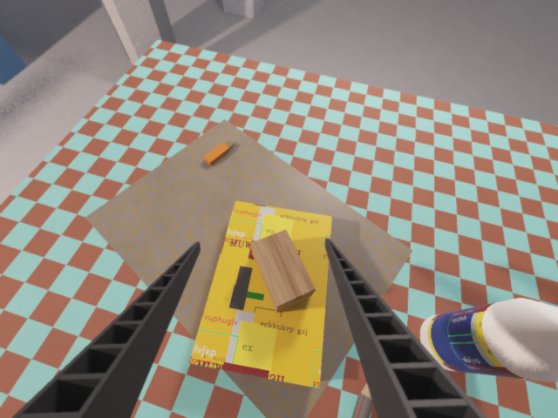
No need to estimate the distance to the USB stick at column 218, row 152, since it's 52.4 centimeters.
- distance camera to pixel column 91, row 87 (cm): 199.4
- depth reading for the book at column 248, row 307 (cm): 35.8
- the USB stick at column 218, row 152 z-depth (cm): 52.4
